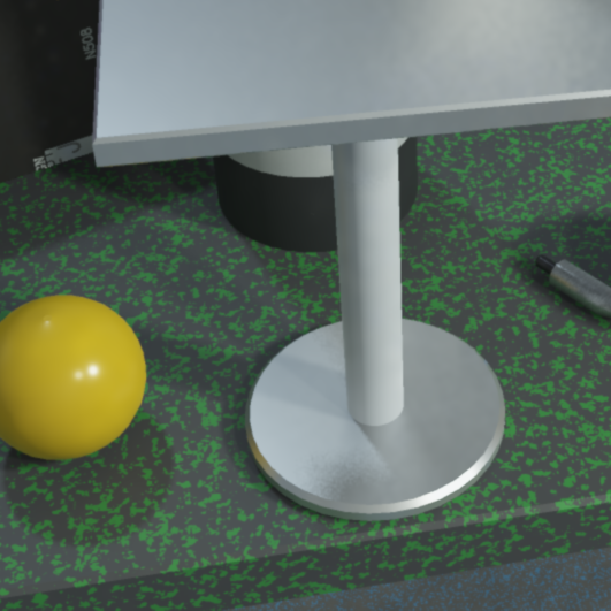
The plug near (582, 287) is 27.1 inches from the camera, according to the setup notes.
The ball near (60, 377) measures 2.8 inches across.
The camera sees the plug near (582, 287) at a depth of 27.1 inches.
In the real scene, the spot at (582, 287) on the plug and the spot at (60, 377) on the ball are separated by 10.2 inches, point to point.
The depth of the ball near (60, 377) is 22.5 inches.
